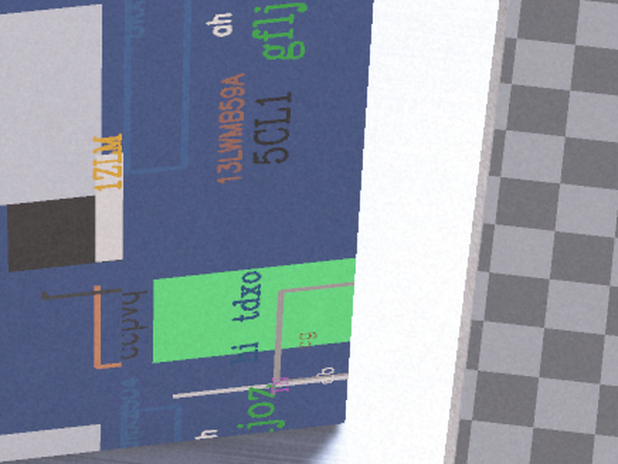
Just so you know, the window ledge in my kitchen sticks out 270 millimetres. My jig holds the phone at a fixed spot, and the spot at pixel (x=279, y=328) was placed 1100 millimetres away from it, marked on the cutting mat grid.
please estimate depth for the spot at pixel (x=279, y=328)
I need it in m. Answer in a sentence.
It's 1.1 m away.
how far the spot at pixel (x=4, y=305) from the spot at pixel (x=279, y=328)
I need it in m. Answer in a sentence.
I get 0.059 m.
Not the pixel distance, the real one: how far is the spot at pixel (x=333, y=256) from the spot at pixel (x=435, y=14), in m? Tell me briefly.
Straight line: 0.13 m.
